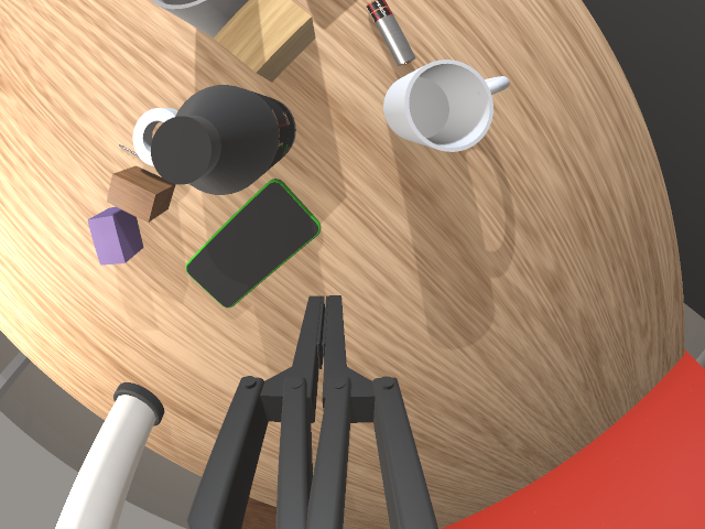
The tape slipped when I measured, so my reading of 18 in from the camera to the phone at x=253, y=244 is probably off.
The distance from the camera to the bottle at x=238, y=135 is 6 in.
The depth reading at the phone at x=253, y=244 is 12 in.
